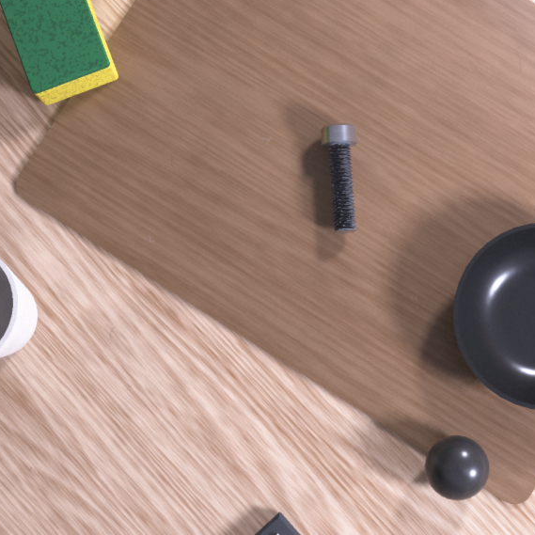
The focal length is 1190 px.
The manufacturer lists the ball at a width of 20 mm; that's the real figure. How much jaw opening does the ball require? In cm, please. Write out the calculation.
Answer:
Physical size ≈ 2.0 cm (from the question)
So the width is 2.0 cm.
